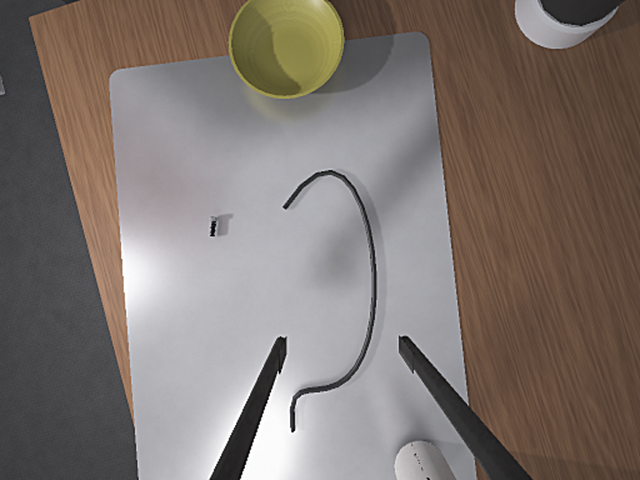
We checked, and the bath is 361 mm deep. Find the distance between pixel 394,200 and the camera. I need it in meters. The camera is 0.251 metres from pixel 394,200.
